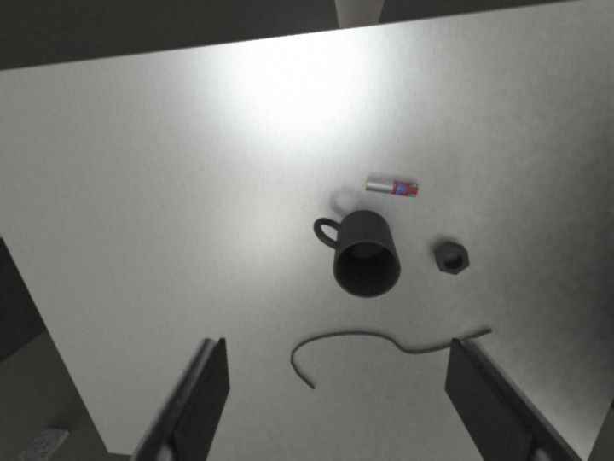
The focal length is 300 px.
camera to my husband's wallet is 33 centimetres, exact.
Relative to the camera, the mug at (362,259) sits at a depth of 43 centimetres.
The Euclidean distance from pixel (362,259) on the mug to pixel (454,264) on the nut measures 13 centimetres.
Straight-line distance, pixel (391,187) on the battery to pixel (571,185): 22 centimetres.
